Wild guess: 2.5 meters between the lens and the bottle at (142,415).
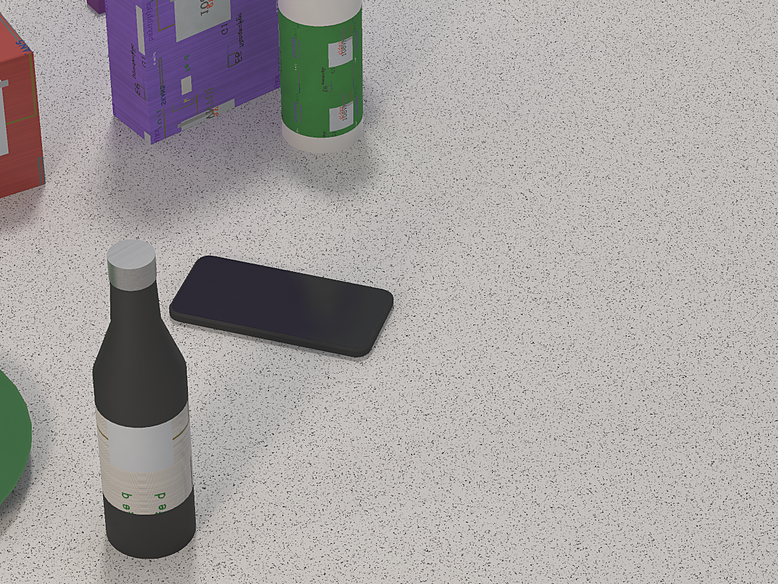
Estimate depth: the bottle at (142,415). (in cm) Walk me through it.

Physical span ≈ 6.0 cm
Edge pixels: (94, 403), (188, 395)
Apparent span = √((188 - 94)² + (403 - 395)²) = 94 px
Focal length ≈ 2890 px
Depth = focal length × physical span / apparent span = 2890 × 6.0 / 94 = 184.5 cm
